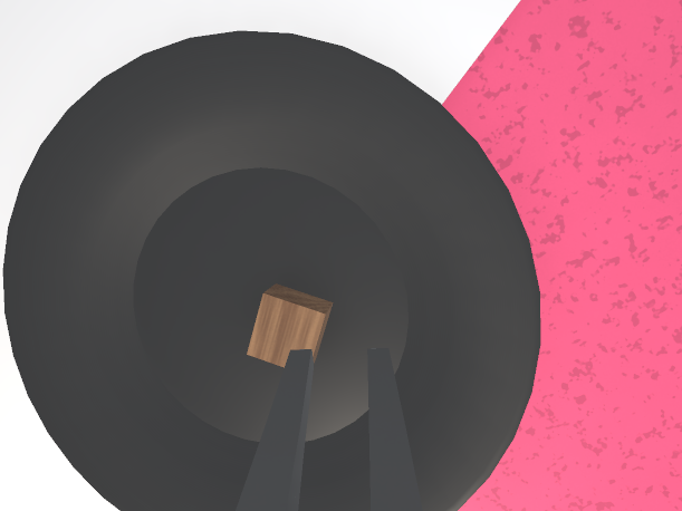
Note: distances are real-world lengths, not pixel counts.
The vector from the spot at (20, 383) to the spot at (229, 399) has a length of 109mm.
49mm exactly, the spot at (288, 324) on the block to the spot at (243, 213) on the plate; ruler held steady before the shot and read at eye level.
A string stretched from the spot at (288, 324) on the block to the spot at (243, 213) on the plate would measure 49mm.
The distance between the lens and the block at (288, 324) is 163mm.
